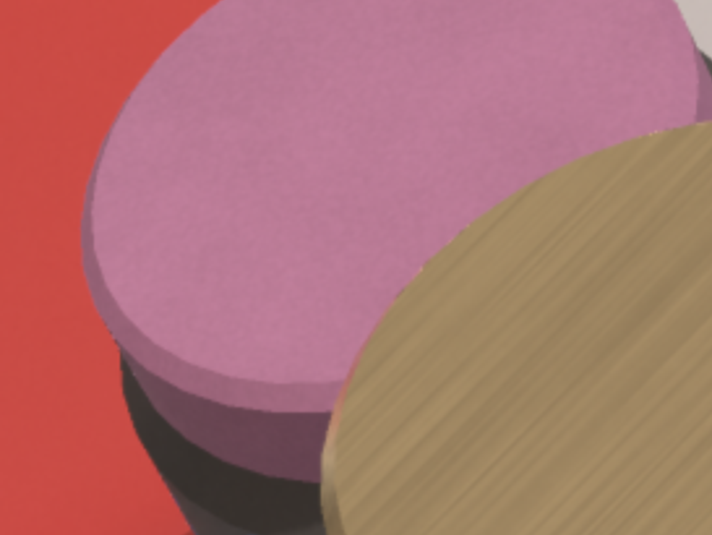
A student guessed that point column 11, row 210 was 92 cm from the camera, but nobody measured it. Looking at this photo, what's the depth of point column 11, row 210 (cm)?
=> 92.3 cm.
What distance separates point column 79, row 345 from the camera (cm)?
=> 90.4 cm.
